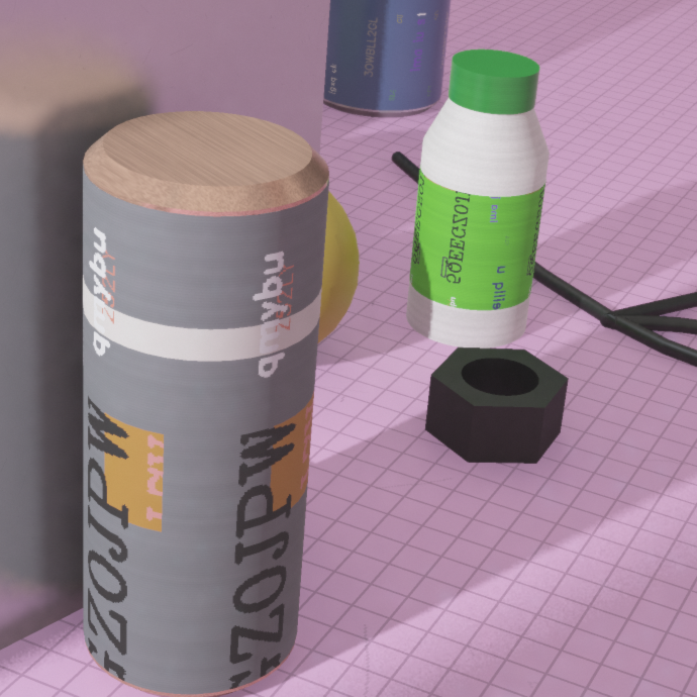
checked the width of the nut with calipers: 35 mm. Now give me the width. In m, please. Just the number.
0.035

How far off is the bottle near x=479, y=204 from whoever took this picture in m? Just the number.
0.447

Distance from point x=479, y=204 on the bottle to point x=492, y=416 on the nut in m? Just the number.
0.07

